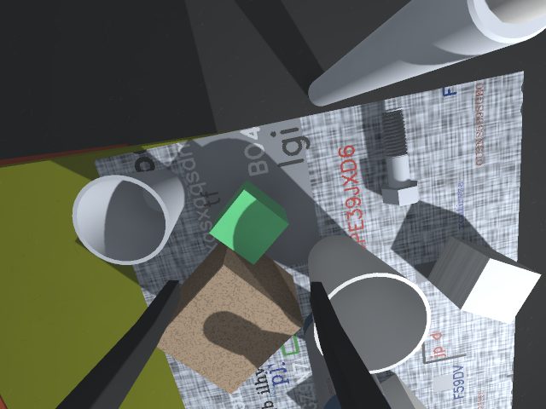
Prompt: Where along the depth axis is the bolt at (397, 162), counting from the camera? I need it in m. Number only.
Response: 0.263

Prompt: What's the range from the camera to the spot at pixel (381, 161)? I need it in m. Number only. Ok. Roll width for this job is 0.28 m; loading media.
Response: 0.287

